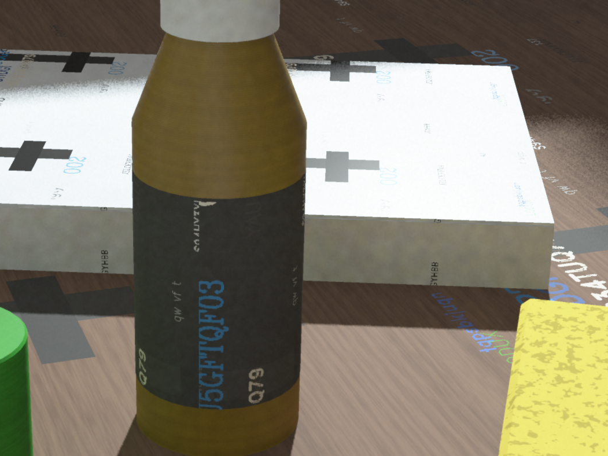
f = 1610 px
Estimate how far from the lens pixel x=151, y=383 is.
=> 43.1cm
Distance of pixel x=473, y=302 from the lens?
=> 52.2cm
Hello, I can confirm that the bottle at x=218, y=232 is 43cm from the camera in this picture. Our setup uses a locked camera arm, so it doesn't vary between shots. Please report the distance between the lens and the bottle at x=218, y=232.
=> 43cm
